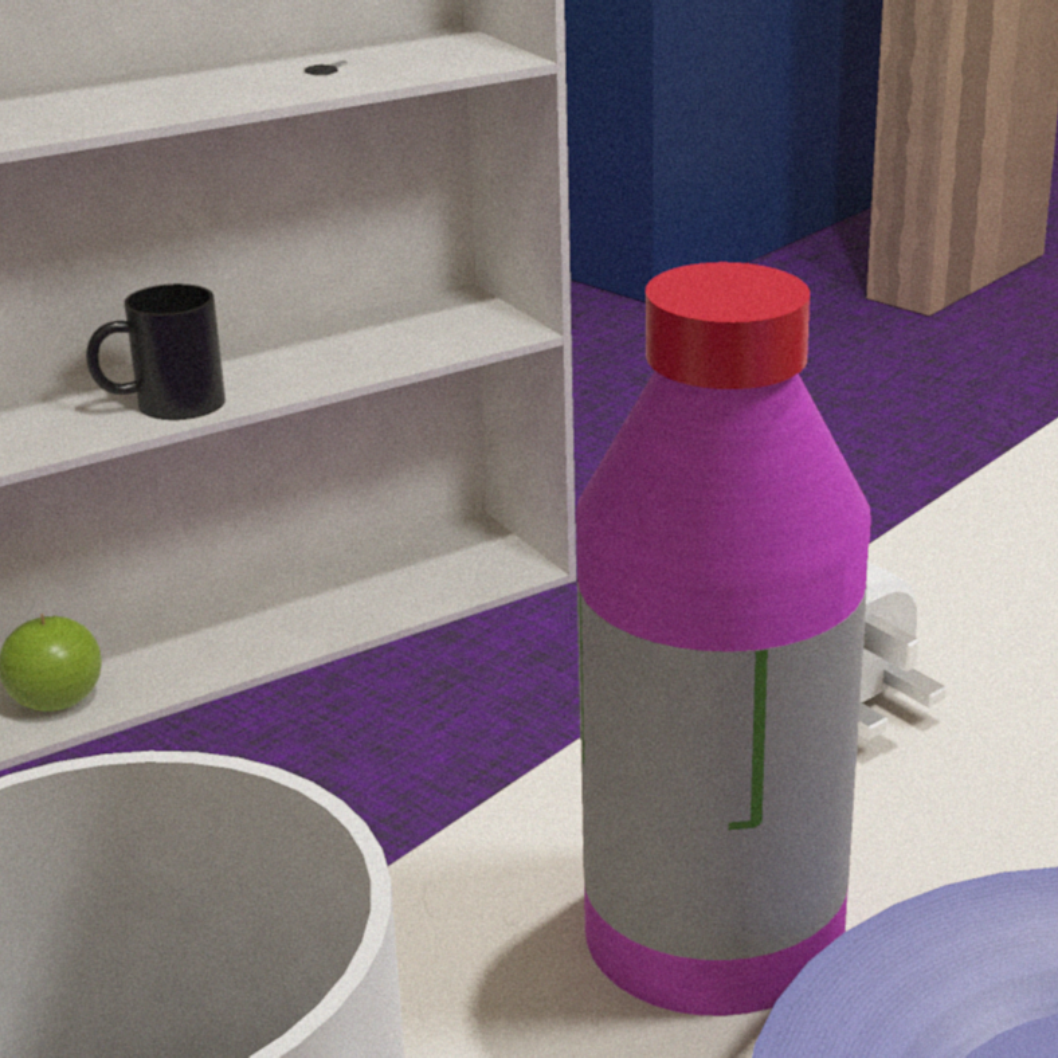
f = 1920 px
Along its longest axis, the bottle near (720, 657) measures 0.154m.
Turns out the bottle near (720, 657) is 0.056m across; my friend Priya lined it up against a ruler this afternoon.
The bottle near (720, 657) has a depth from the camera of 0.364m.
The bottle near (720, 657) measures 0.056m across.
